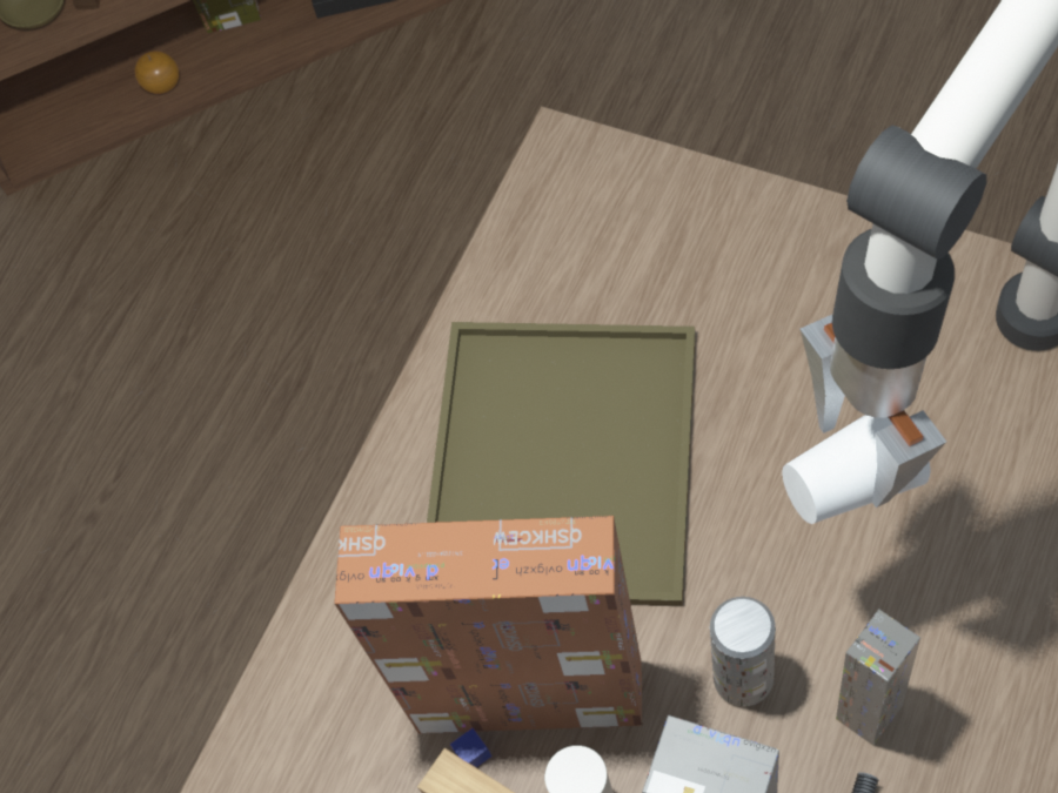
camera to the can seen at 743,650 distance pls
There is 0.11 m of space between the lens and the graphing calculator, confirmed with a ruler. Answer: 1.28 m
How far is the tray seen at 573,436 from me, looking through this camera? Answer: 1.52 m
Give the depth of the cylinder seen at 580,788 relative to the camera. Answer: 1.28 m
